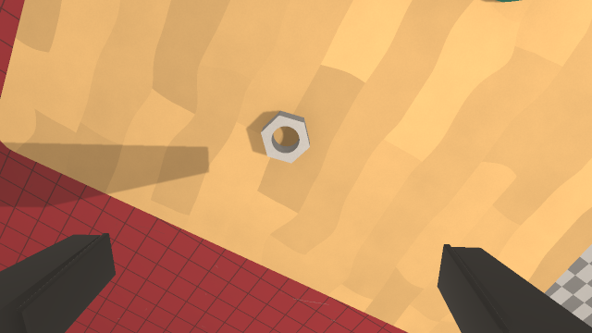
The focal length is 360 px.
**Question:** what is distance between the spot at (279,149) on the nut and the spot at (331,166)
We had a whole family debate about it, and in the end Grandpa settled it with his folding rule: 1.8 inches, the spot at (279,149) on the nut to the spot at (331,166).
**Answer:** I'll go with the given 1.8 inches.

